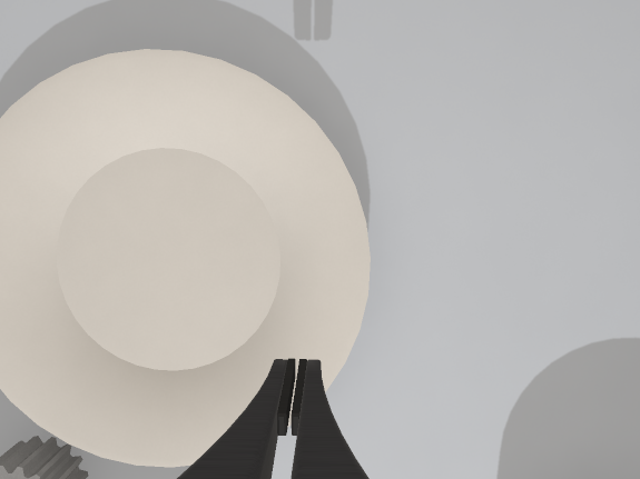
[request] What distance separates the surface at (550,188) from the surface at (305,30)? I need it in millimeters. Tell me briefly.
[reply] 115 mm or so.
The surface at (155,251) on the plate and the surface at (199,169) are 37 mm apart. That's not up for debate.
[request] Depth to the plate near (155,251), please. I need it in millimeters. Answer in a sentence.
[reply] That's 195 mm.
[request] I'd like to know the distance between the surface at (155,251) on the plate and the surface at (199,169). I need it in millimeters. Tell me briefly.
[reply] 37 mm
